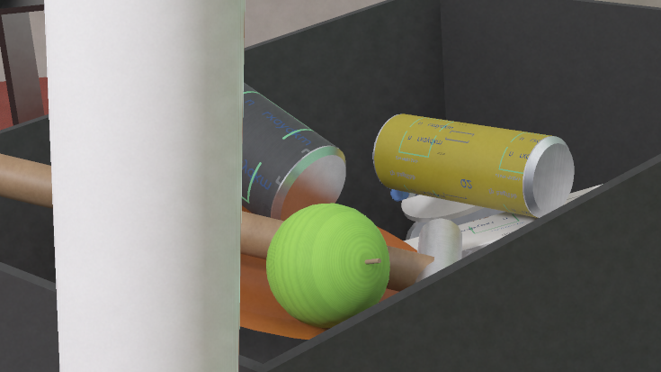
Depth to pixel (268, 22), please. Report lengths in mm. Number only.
4282

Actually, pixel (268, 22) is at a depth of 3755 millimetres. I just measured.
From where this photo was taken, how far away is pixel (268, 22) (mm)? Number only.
3755

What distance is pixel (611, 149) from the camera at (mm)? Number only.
1046

